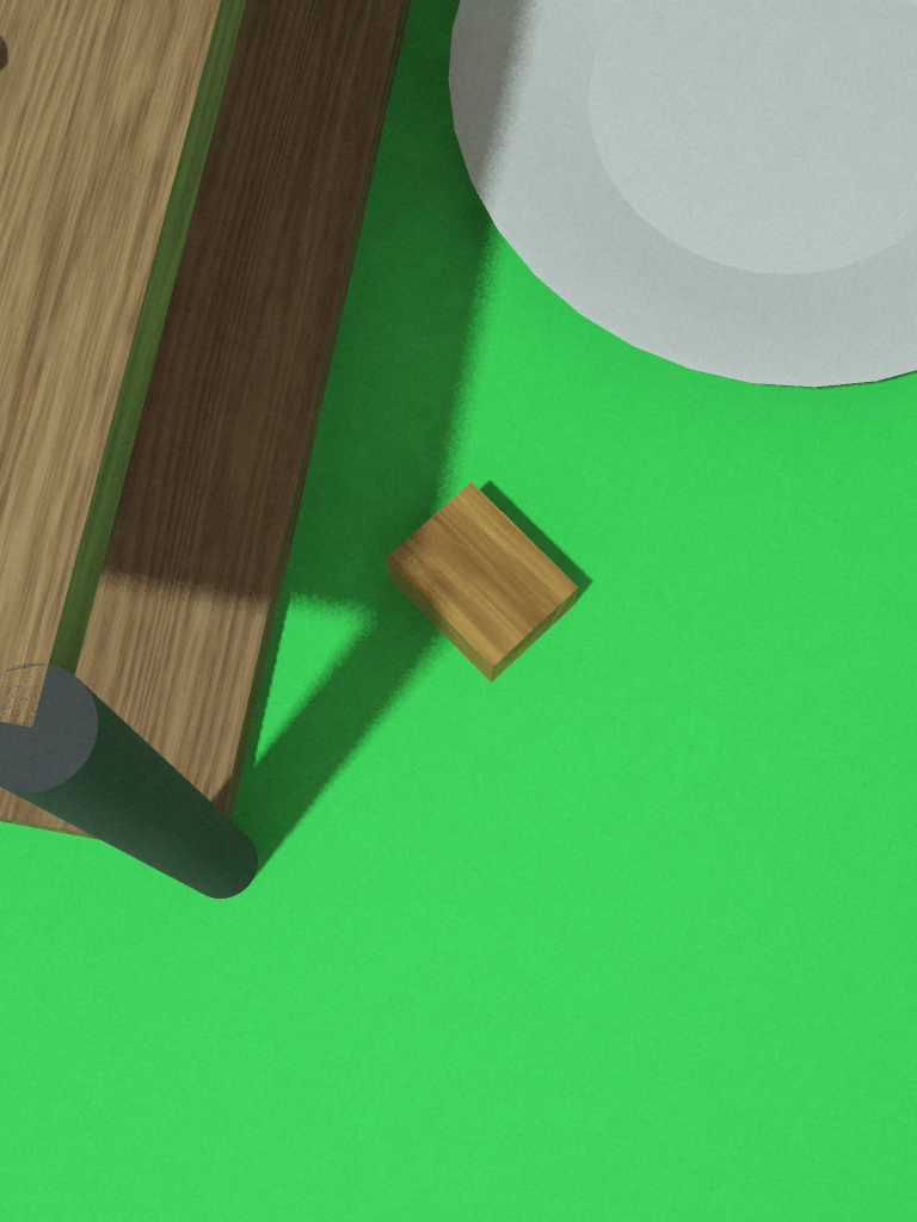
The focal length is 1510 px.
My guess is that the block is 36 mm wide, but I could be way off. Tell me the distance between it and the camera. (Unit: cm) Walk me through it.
Real size ≈ 4.9 cm
Opposite edges: (424, 524), (538, 638)
Size in pixels = √((538 - 424)² + (638 - 524)²) = 161 px
Distance = focal length × real size / size in pixels = 1510 × 4.9 / 161 = 46.0 cm
